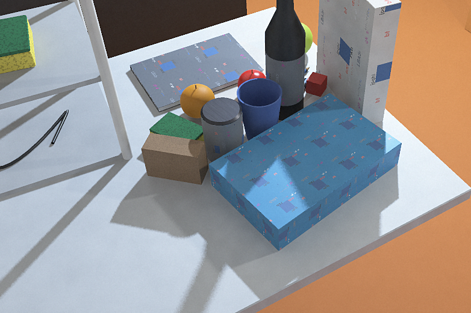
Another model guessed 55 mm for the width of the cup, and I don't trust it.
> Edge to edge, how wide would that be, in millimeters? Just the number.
72
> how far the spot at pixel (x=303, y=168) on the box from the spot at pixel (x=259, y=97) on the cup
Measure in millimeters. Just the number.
196
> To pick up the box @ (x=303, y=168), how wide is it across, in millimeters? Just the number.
195
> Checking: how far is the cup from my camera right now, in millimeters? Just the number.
1115
